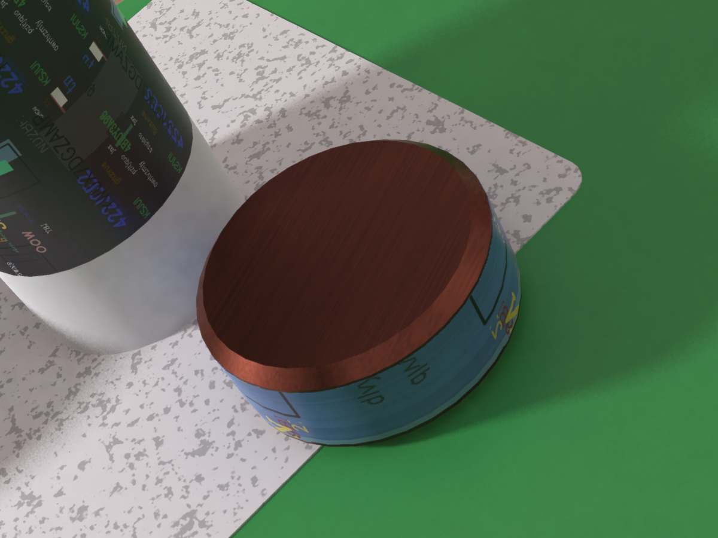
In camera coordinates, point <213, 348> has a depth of 35 centimeters.
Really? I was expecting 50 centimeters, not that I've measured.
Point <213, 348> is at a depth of 35 centimeters.
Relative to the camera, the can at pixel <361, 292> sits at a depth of 34 centimeters.
